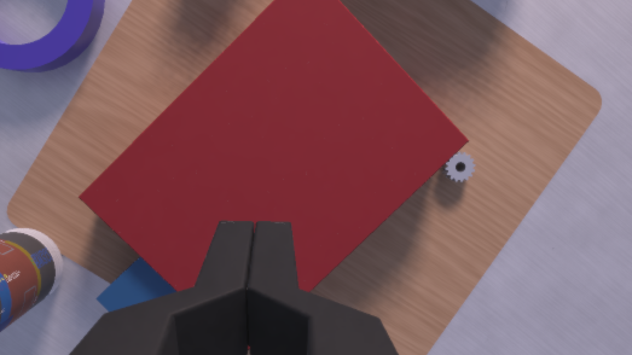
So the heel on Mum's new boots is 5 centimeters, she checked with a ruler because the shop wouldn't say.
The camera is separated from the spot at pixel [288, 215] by 36 centimeters.
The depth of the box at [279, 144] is 35 centimeters.
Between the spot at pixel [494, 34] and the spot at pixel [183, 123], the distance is 24 centimeters.
